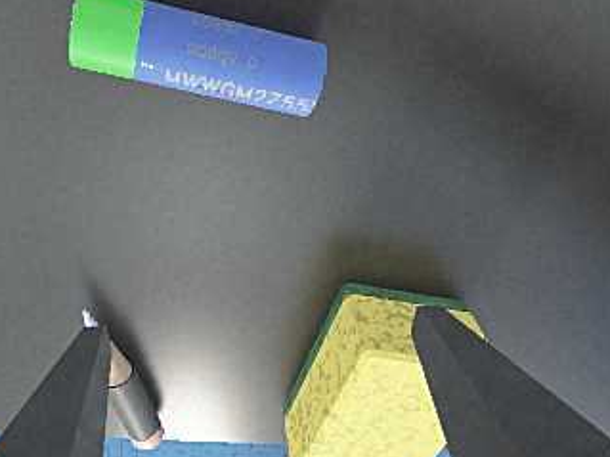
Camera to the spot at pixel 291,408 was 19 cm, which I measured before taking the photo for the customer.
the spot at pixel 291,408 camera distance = 19 cm.
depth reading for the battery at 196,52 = 11 cm.
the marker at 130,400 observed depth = 17 cm.
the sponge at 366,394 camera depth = 15 cm.
